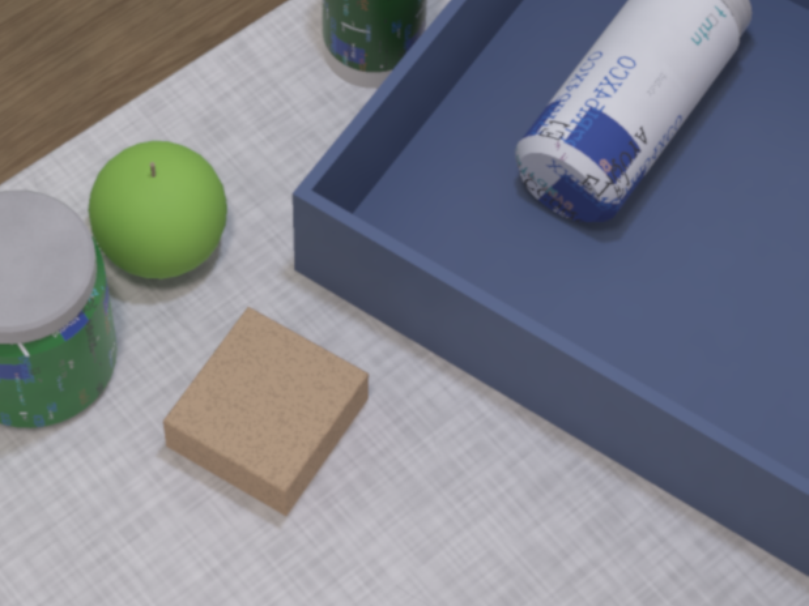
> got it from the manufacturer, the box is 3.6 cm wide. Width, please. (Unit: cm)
3.6 cm
